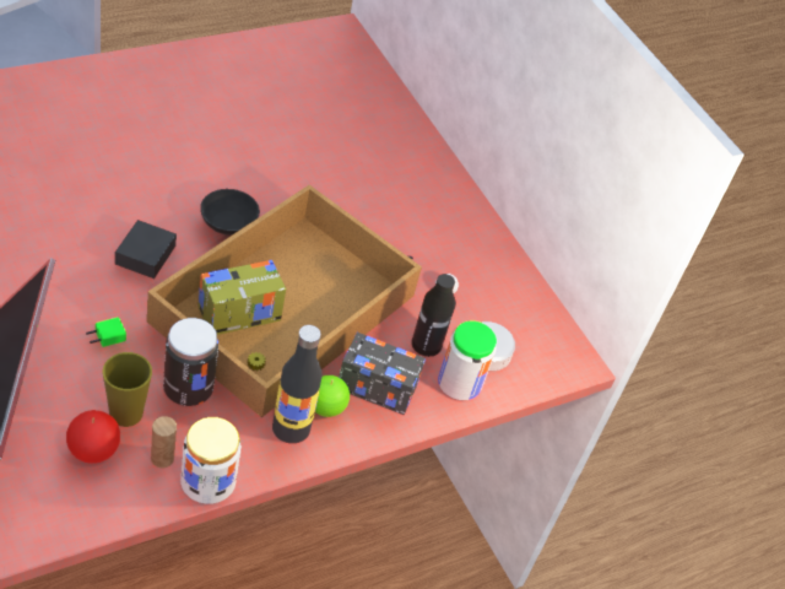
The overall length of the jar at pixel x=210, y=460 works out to 0.13 m.
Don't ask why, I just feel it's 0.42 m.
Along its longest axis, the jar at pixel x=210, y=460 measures 0.13 m.
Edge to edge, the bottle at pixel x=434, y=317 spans 0.05 m.
